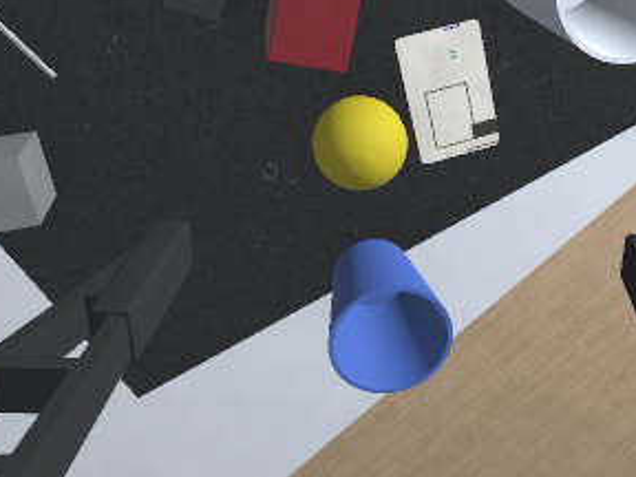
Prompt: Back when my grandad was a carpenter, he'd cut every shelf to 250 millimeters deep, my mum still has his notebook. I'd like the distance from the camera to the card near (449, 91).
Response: 486 millimeters

